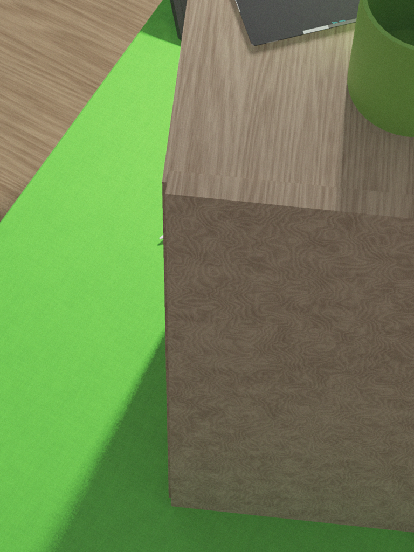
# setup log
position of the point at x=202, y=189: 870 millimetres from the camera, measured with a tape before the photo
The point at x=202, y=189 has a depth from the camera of 870 millimetres.
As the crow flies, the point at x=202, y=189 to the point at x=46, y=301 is 579 millimetres.
